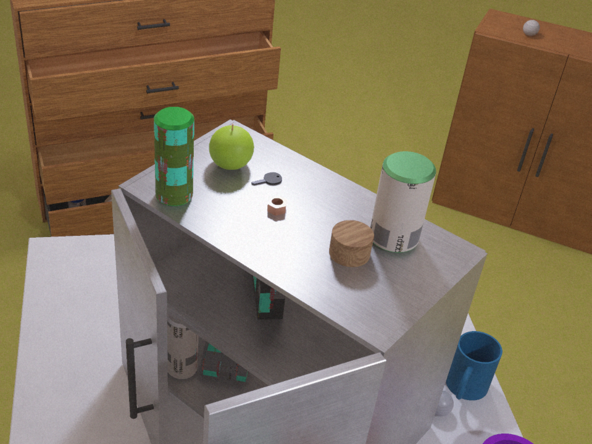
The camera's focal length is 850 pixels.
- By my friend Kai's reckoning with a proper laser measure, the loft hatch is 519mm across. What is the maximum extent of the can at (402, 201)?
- 133mm.
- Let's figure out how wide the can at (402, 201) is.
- 65mm.
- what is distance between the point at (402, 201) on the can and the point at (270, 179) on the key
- 231mm.
